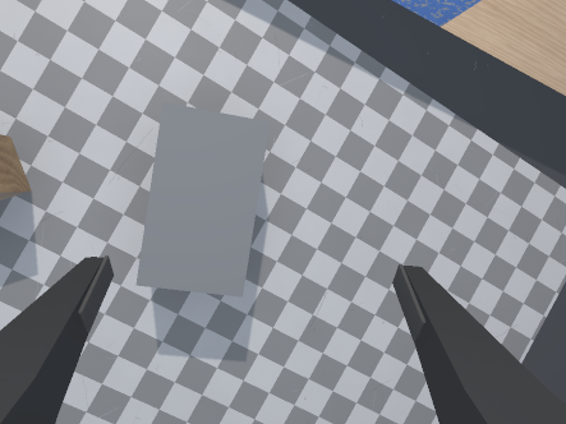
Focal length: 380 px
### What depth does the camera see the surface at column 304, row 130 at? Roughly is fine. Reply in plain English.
It's 24 centimetres away.

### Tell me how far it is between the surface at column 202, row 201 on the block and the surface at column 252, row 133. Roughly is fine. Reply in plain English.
My estimate is 4 centimetres.

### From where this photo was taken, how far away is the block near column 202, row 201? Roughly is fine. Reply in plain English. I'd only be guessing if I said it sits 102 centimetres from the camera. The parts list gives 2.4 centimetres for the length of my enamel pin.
That's 19 centimetres.

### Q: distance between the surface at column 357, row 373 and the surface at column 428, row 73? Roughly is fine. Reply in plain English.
Somewhere around 21 centimetres.

